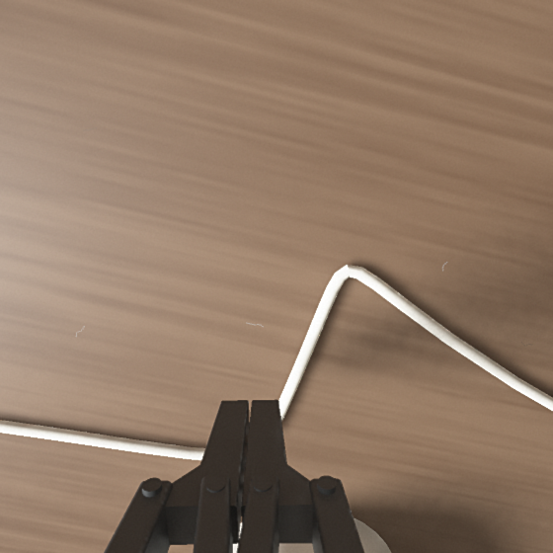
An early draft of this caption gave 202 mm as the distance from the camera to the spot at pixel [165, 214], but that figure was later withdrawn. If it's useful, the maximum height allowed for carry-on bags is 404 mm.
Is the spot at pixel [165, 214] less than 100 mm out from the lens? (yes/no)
no
